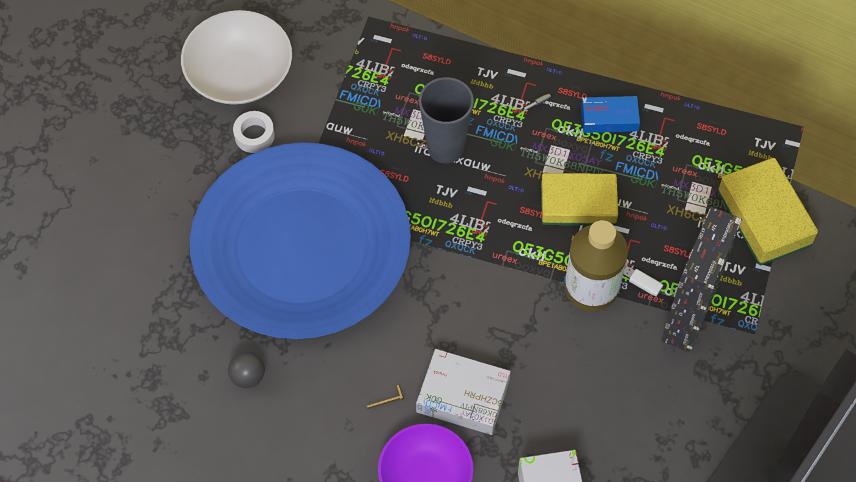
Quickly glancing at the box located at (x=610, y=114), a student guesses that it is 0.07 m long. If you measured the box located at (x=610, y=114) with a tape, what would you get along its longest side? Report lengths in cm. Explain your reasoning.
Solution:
Depth ≈ 201.8 cm
Endpoints: (582, 115), (638, 113)
Apparent size = √((638 − 582)² + (115 − 113)²) = 56 px
Focal length ≈ 1600 px
Actual size = depth × apparent size ÷ focal length = 201.8 × 56 ÷ 1600 = 7.1 cm
